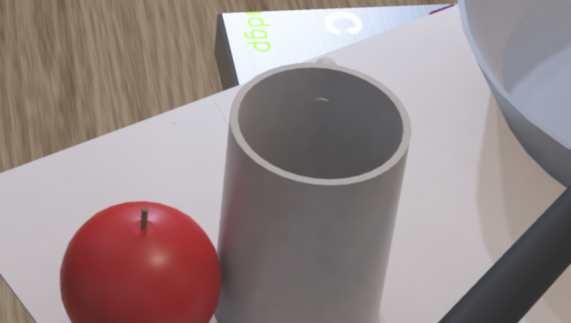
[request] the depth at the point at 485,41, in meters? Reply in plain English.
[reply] The camera is 0.916 m from the point at 485,41.
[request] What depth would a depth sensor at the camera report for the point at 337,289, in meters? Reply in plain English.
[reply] Maybe 0.761 m.
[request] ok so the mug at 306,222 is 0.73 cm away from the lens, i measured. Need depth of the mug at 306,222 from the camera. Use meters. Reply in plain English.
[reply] About 0.734 m, going by the photo. Is 0.73 cm a typo?
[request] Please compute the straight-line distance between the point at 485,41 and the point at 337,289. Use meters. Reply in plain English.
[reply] Somewhere around 0.2 m.
